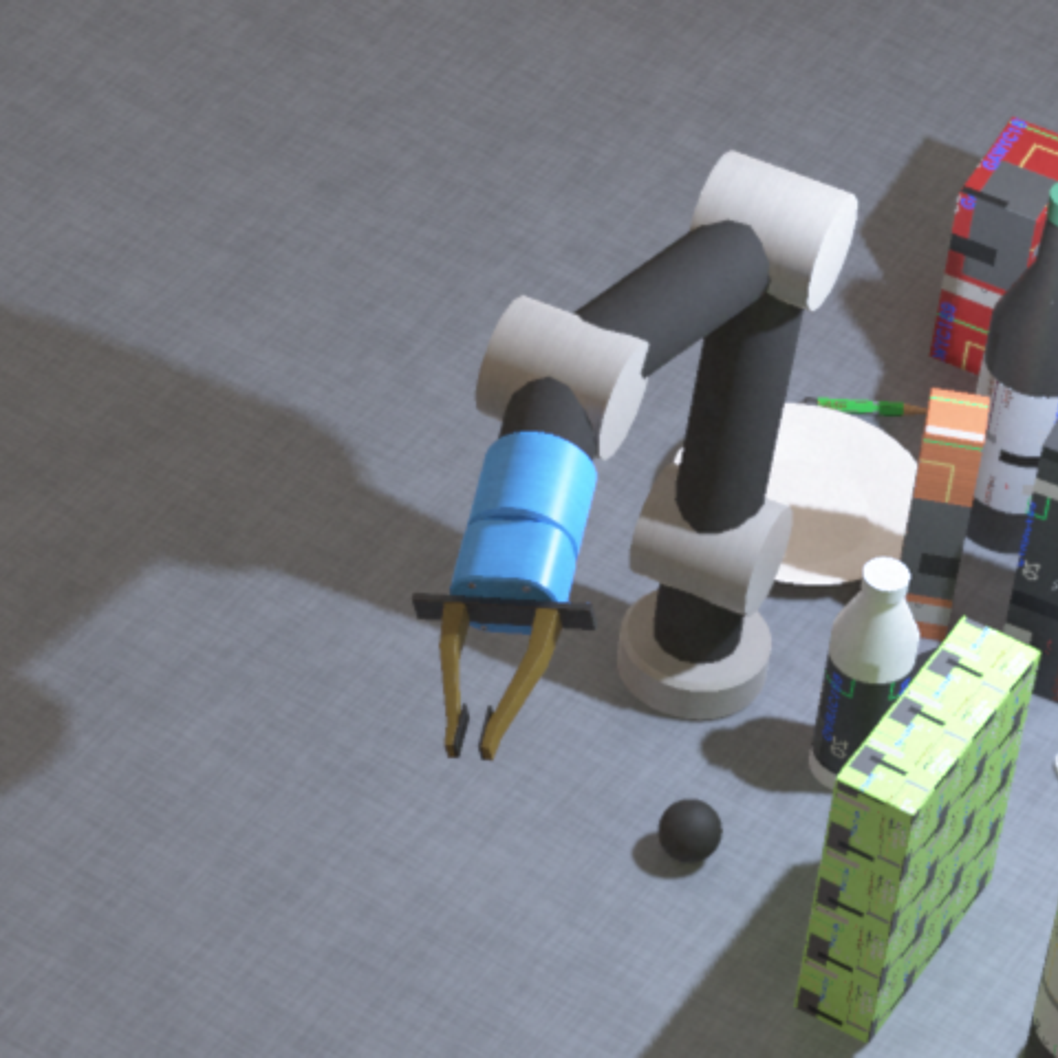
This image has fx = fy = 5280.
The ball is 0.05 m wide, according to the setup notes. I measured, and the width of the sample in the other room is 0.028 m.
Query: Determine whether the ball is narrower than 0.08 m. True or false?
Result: true
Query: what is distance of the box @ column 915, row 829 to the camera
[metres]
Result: 4.03 m
